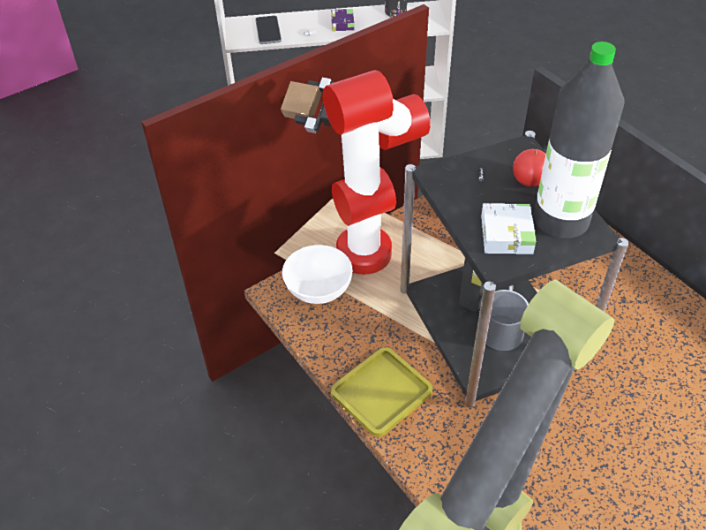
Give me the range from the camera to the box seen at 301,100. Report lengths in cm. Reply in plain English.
It's roughly 167.7 cm from the lens.

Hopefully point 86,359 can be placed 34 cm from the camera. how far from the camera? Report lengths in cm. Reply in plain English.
It's about 239.3 cm away.

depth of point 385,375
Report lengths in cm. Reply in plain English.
Close to 147.7 cm.

